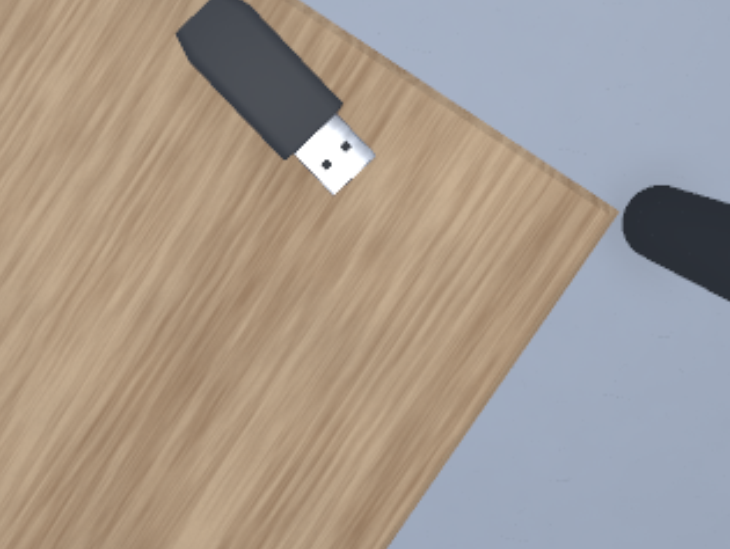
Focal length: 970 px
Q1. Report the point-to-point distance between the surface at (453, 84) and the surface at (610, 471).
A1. About 20 in.

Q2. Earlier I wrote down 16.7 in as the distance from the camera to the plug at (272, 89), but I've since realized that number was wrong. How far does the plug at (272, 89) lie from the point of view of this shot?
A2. About 7.4 in.

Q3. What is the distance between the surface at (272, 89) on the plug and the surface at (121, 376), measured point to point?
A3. About 2.8 in.

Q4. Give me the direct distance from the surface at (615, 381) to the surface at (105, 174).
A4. About 42.7 in.

